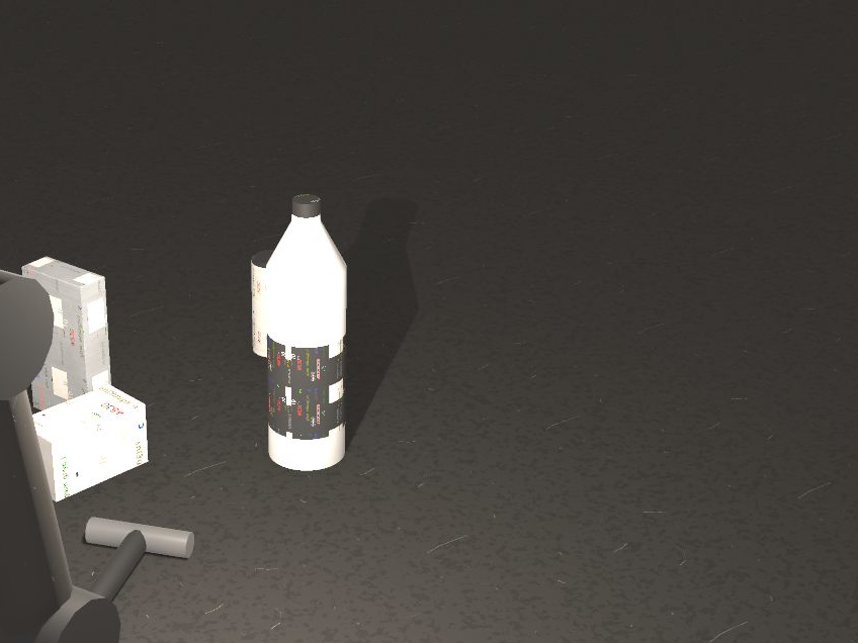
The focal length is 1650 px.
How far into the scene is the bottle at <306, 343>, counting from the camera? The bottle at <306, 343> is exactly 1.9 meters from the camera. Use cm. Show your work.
Distance ≈ 190.0 cm (from the question)
No estimate is needed, so the answer is 190.0 cm.
